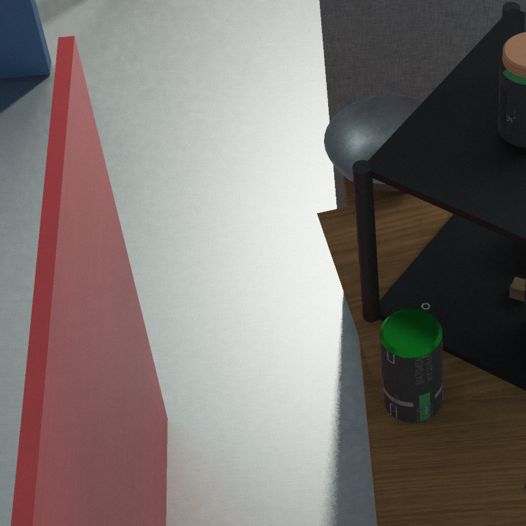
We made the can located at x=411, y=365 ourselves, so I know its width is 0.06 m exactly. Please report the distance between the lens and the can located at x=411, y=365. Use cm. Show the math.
Real size = 6.0 cm (given)
Endpoints: (381, 366), (442, 365)
Size in pixels = √((442 − 381)² + (366 − 365)²) = 61 px
Focal length ≈ 1470 px
Distance from the camera = focal length × real size / size in pixels = 1470 × 6.0 / 61 = 144.6 cm
